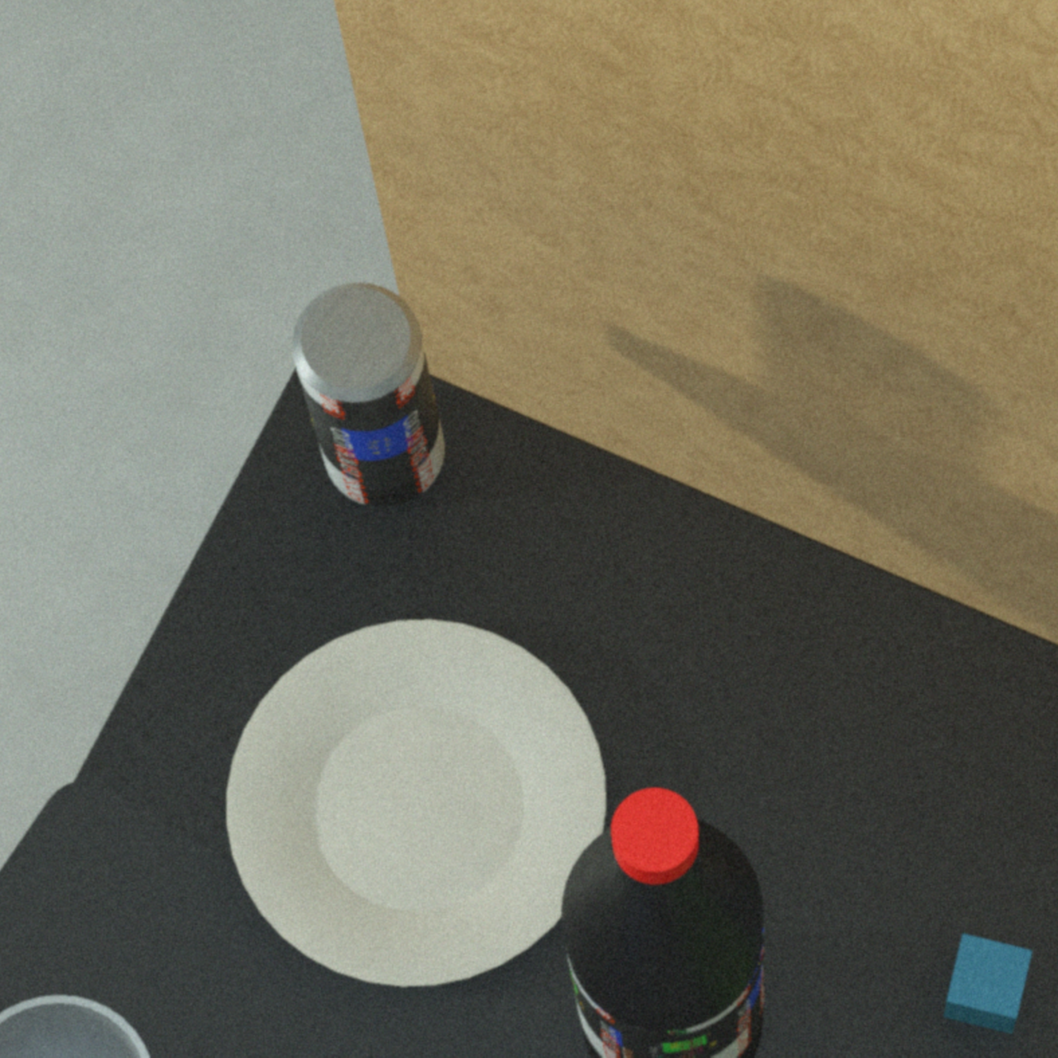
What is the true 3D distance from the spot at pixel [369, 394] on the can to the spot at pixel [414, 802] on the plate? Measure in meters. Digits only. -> 0.19
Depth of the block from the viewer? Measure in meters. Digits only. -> 1.61
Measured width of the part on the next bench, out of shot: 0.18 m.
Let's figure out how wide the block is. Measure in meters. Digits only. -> 0.03
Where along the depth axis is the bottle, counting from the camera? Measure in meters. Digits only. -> 1.42
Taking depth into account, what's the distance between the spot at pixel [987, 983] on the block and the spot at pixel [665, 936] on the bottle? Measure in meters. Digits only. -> 0.24
